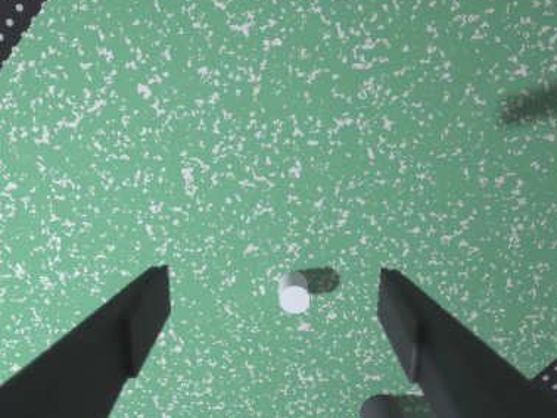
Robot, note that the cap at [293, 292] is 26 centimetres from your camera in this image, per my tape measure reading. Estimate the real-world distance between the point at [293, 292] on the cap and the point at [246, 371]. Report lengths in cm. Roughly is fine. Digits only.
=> 10
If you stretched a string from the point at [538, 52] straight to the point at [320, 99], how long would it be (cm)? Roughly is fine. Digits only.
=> 15
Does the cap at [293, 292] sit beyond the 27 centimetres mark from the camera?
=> No
